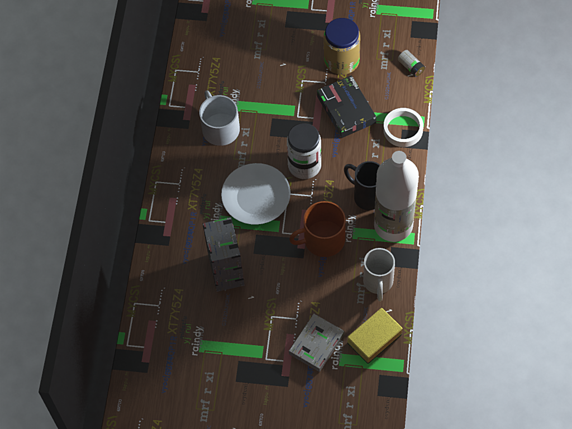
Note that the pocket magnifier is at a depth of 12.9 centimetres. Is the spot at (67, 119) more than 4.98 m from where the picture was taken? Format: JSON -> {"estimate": false}
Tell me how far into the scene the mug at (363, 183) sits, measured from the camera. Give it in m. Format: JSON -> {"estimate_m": 3.29}
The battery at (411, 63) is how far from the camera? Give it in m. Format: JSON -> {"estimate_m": 3.41}
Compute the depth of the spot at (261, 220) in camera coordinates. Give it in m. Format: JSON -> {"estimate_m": 3.25}
